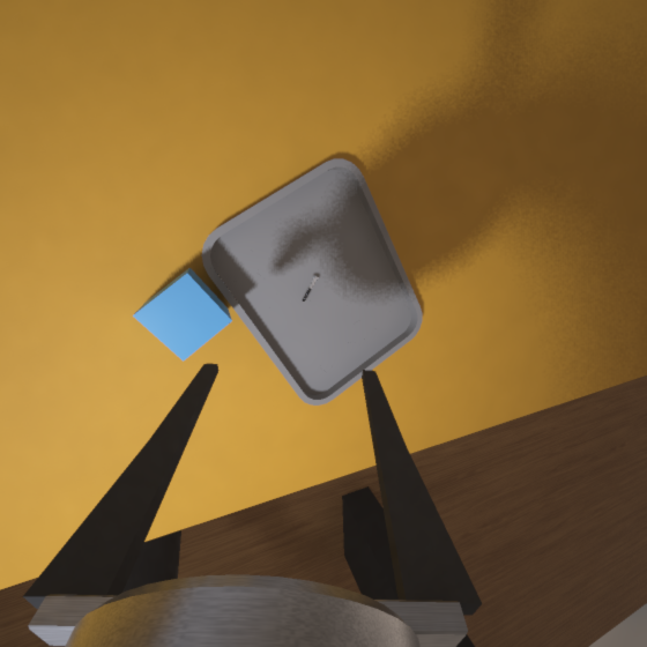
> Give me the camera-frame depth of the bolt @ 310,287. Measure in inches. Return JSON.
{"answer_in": 9.6}
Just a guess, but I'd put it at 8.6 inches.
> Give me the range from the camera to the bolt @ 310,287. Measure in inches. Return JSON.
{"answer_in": 9.6}
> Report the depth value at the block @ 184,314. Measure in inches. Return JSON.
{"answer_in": 7.3}
